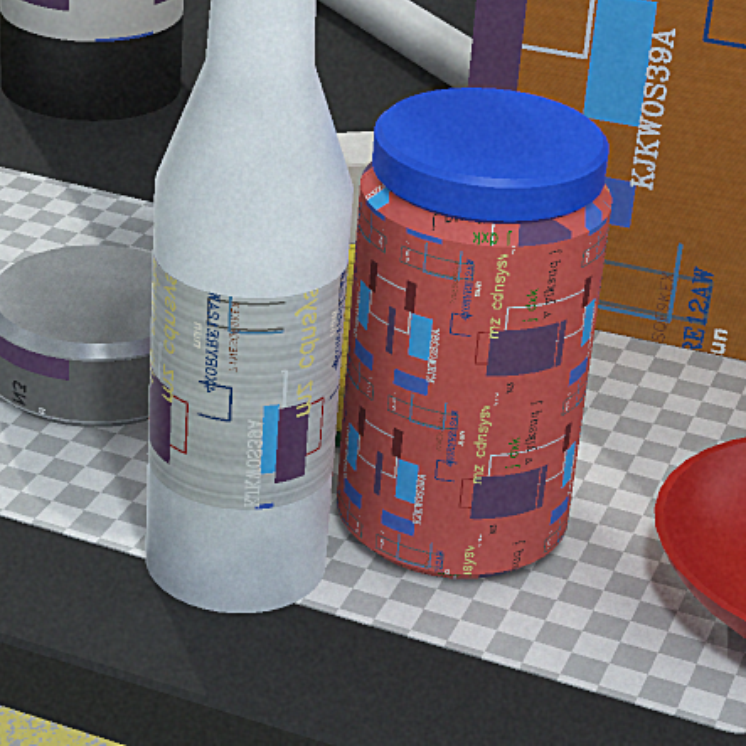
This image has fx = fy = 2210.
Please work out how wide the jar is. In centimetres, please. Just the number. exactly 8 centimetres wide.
8
